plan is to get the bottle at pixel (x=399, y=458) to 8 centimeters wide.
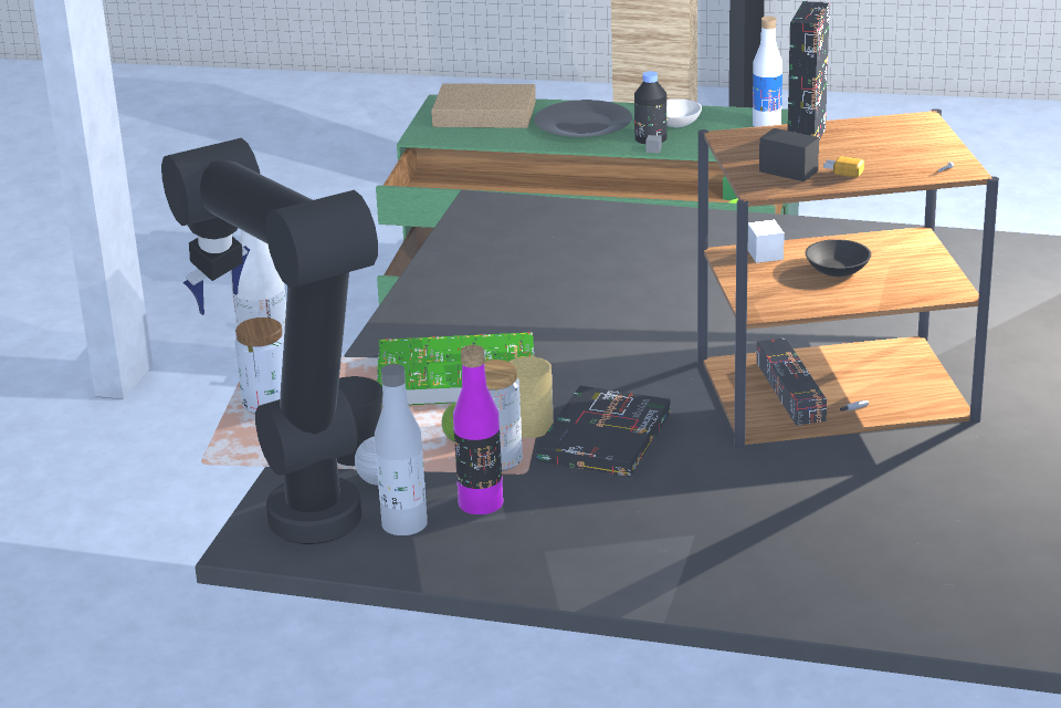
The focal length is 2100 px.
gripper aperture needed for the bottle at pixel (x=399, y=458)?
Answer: 6 centimeters
